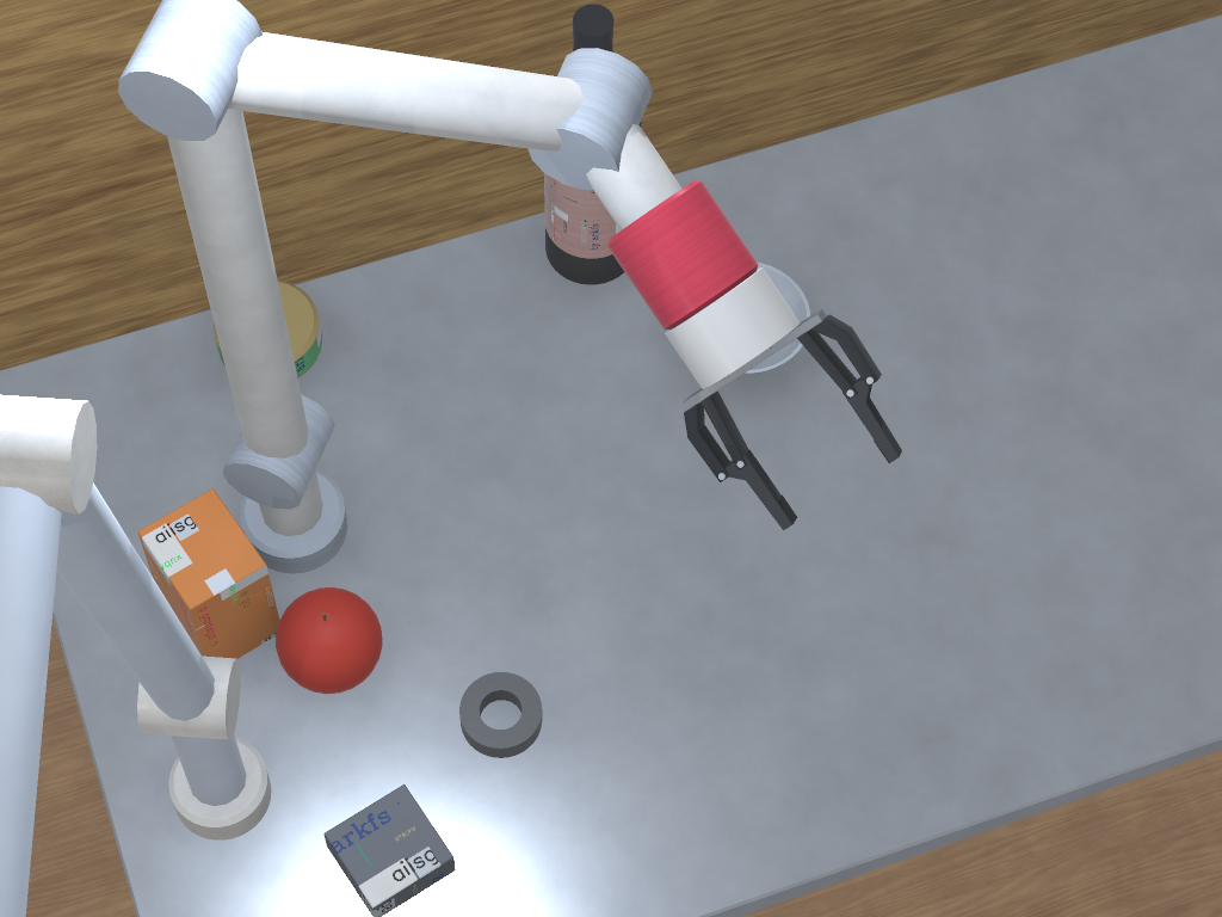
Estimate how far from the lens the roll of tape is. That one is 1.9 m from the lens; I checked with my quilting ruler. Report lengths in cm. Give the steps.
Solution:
Depth ≈ 190.0 cm, as given
There's nothing to calculate: the depth is 190.0 cm.
